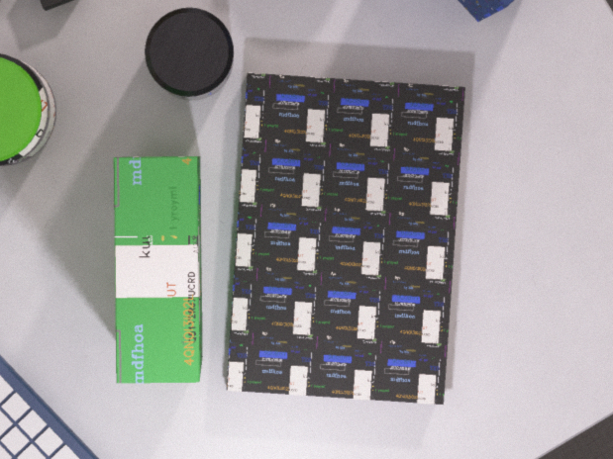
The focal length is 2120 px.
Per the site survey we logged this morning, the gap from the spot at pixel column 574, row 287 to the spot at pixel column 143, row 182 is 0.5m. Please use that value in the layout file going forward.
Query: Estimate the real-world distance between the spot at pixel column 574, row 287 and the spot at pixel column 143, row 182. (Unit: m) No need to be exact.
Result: 0.5
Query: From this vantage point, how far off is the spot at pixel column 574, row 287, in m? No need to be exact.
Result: 2.1
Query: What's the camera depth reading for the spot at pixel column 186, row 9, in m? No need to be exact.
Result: 2
